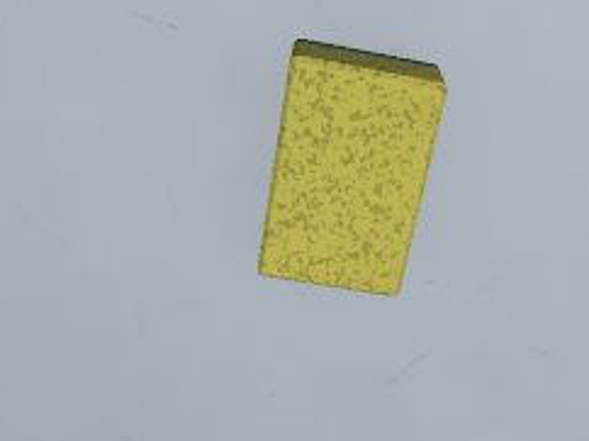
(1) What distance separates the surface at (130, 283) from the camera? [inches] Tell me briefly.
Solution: It's about 15 inches away.
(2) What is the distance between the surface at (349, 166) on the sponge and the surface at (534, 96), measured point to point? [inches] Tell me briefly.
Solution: 3.3 inches or so.
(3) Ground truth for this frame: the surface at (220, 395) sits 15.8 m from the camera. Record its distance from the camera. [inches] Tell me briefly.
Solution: Roughly 15.8 inches. The 15.8 m figure must have the wrong number or unit.
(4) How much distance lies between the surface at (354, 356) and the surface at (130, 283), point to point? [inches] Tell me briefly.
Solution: Approximately 4.1 inches.
